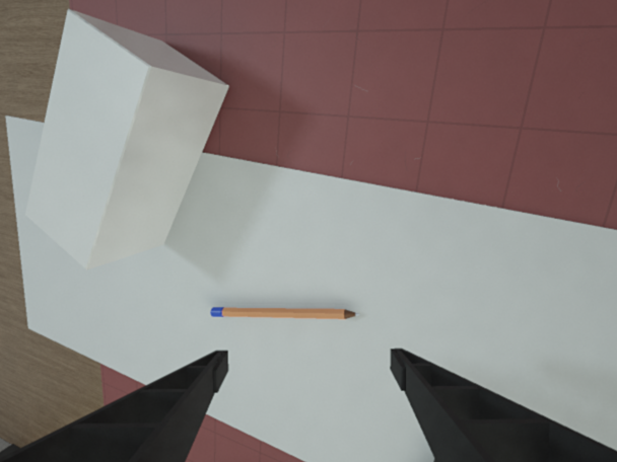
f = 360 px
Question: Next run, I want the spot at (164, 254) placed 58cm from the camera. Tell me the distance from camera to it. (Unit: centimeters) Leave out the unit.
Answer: 28.5

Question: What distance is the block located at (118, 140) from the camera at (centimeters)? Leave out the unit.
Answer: 19.1

